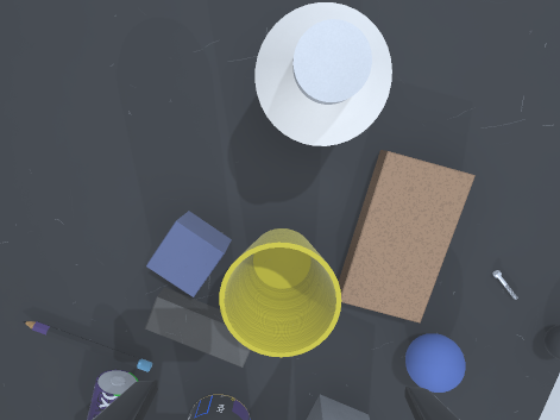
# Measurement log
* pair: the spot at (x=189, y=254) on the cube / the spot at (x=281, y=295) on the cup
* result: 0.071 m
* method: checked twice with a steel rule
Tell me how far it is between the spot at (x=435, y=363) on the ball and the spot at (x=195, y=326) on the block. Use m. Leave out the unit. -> 0.162
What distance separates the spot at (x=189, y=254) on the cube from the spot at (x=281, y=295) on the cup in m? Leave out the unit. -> 0.071
